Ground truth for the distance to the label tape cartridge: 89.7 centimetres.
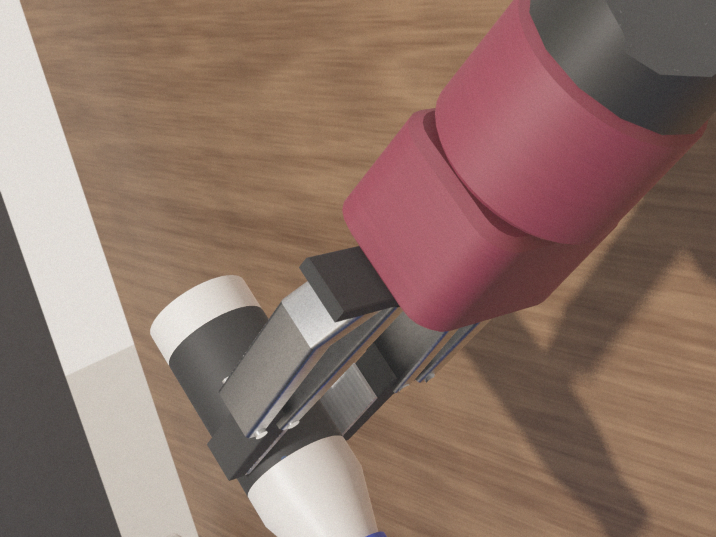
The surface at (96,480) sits 116.3 centimetres from the camera.
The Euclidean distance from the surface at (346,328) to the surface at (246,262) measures 46.9 centimetres.
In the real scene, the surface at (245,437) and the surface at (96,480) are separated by 62.1 centimetres, point to point.
